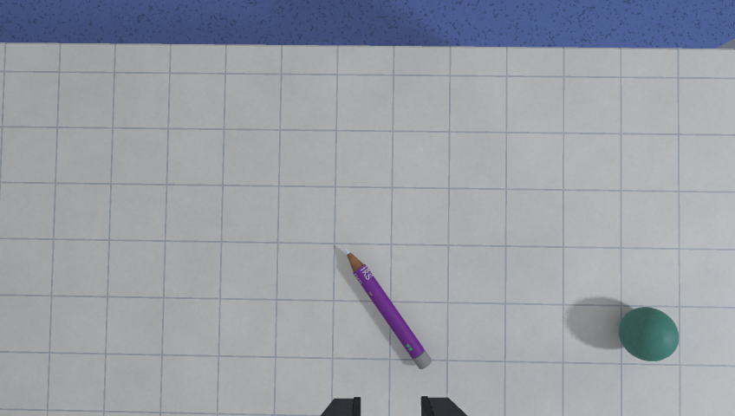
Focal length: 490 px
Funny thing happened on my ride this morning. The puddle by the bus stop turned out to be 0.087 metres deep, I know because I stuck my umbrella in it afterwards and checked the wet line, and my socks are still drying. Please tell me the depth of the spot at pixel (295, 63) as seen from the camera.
About 0.435 metres
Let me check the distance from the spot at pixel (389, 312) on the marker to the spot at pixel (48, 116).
About 0.346 metres
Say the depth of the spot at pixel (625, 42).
About 1.104 metres
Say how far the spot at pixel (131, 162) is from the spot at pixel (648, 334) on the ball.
About 0.451 metres
